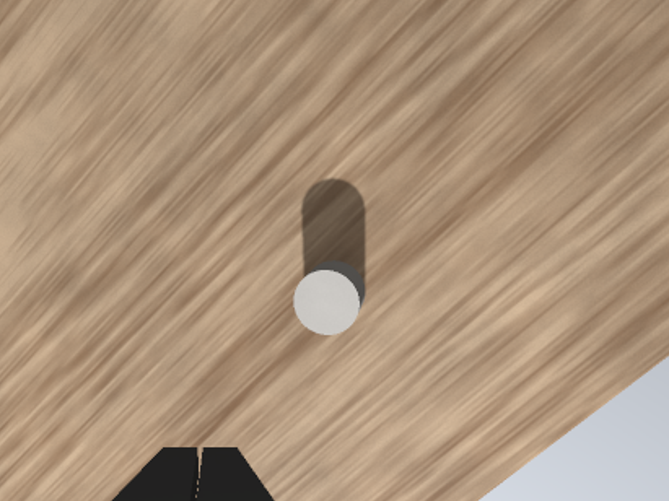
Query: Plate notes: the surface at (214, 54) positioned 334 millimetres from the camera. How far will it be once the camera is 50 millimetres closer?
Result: 284 millimetres
